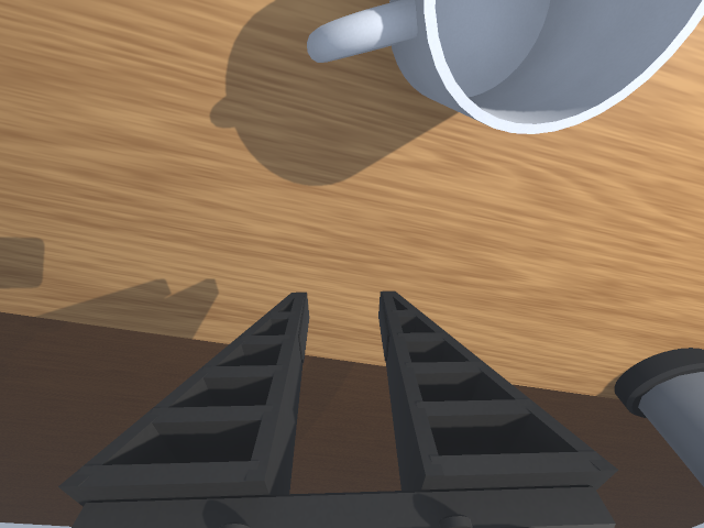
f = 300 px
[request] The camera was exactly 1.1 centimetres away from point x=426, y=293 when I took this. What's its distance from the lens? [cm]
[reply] It looks closer to 24.3 centimetres, so I'd double-check that 1.1 centimetres.
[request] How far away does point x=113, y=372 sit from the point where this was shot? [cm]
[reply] about 170 centimetres
